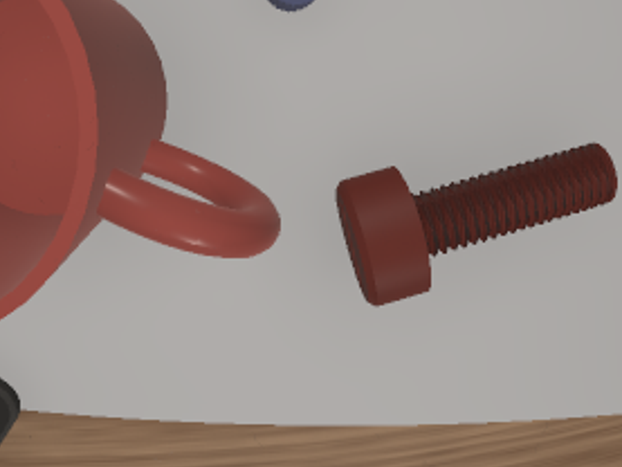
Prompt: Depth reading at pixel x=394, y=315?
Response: ~214 mm

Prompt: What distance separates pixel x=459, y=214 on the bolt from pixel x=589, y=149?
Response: ~49 mm

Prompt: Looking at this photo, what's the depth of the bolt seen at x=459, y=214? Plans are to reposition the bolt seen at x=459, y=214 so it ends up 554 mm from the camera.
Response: ~180 mm

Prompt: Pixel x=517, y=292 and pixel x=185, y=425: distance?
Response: ~126 mm

